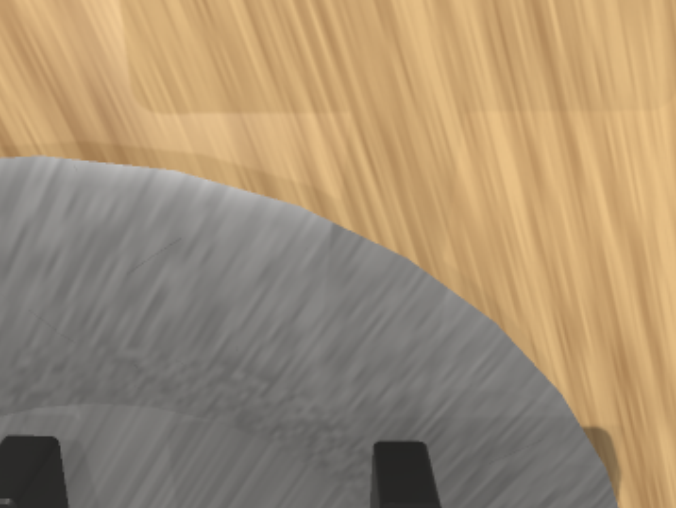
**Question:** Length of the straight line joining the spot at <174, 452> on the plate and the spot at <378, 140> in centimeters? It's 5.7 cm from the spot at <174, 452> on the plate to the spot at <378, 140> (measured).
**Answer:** 5.7 cm

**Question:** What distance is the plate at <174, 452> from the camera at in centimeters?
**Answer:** 10.8 cm

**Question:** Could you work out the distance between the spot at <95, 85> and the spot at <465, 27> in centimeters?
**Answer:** 5 cm

